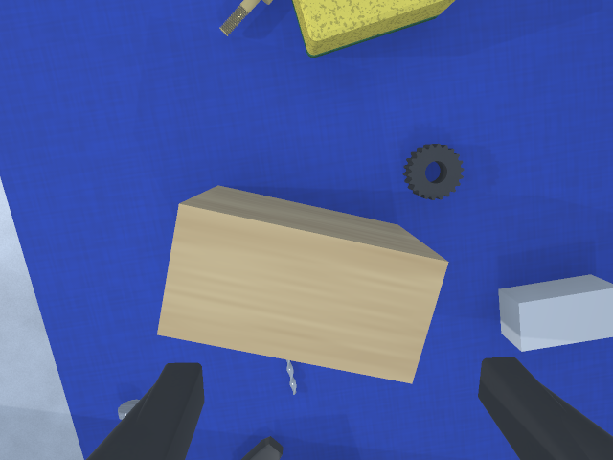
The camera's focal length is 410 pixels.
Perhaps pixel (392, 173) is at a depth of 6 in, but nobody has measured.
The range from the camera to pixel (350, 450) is 10 in.
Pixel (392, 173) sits 9 in from the camera.
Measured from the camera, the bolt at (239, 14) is 8 in away.
